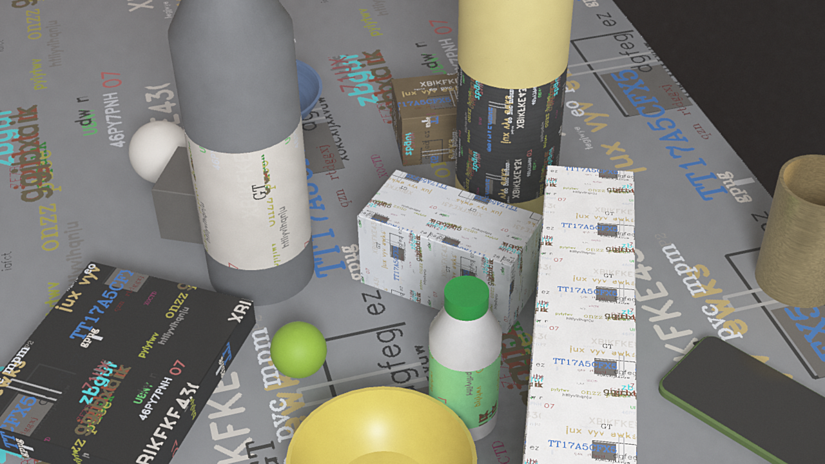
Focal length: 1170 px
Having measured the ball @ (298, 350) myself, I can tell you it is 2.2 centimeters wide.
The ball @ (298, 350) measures 2.2 centimeters across.
